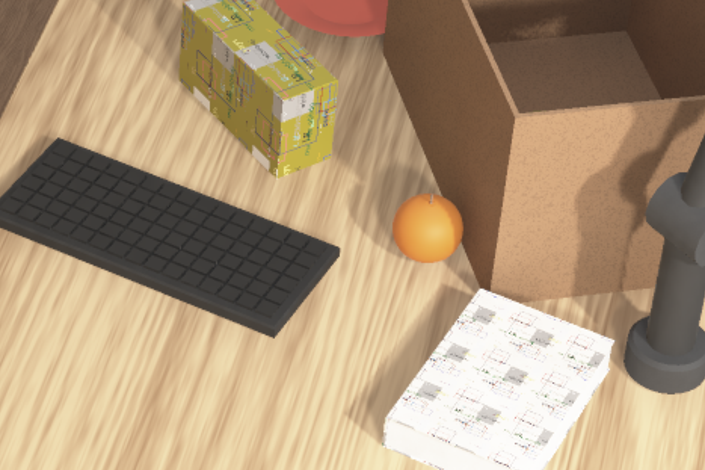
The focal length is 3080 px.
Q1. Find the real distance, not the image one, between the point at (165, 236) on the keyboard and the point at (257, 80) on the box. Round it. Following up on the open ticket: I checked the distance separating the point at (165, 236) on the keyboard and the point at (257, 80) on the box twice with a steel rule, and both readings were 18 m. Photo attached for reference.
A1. It looks closer to 18 cm, so I'd double-check that 18 m.

